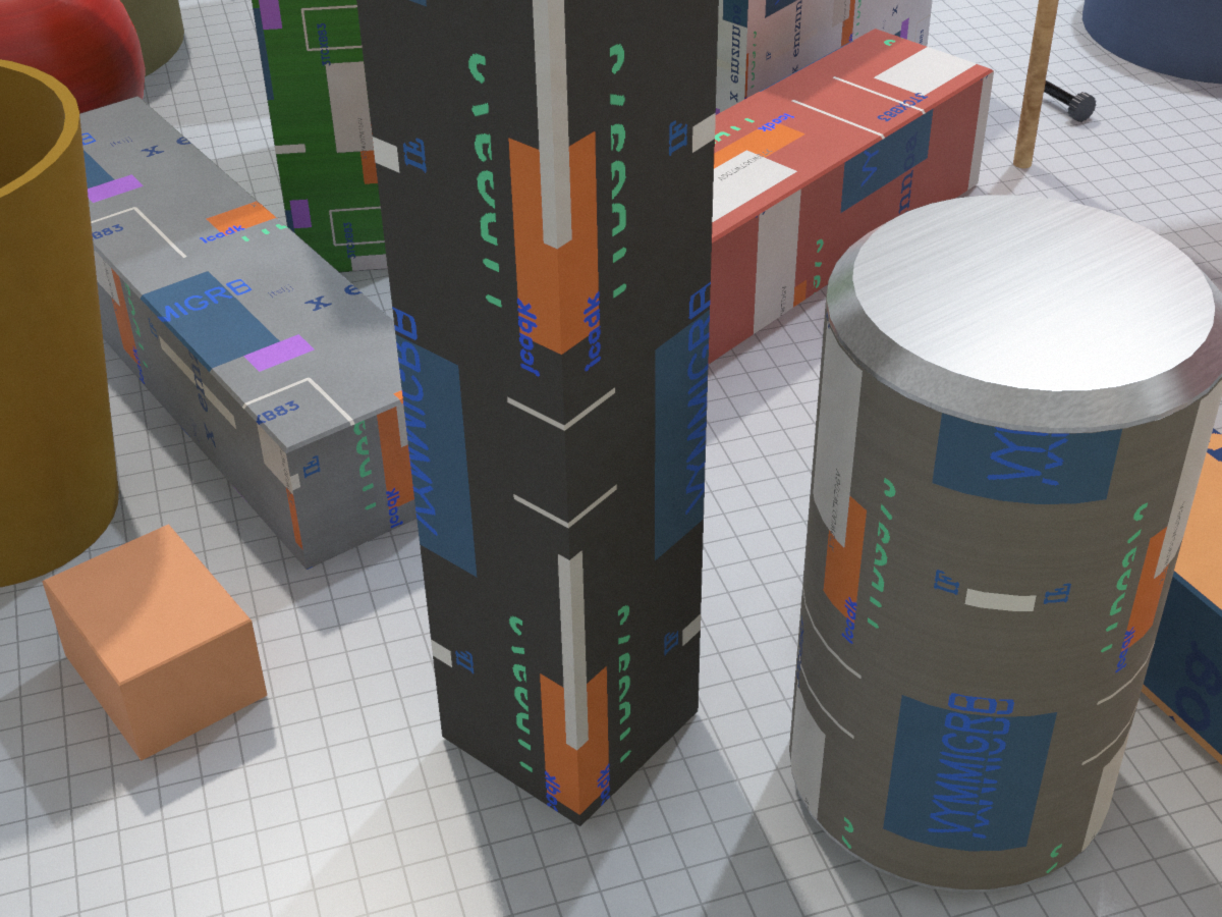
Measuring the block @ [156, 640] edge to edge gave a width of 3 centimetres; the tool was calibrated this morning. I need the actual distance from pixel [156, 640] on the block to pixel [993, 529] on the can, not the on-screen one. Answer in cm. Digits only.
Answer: 13.8
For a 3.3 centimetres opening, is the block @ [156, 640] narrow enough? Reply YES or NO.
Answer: YES.
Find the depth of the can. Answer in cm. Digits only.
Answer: 20.2
